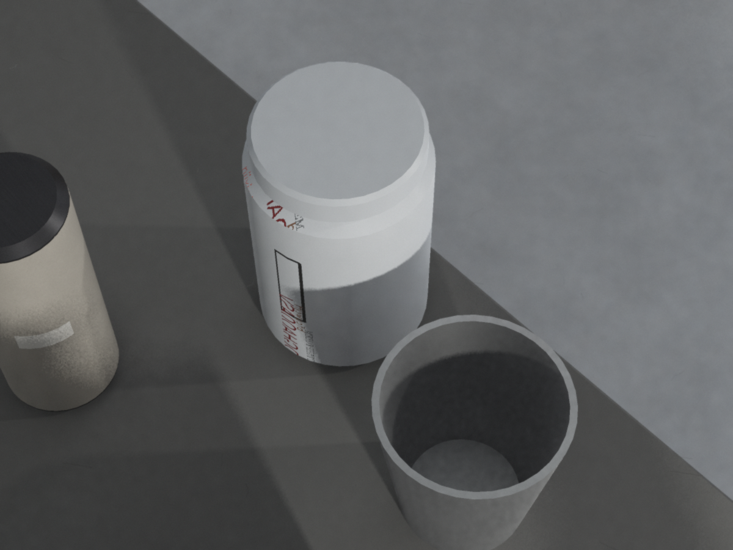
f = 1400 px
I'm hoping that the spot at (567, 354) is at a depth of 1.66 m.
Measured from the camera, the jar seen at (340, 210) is 0.55 m away.
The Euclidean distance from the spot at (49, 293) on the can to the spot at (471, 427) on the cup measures 0.19 m.
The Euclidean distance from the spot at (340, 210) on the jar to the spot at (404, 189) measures 0.03 m.
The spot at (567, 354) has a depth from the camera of 1.38 m.
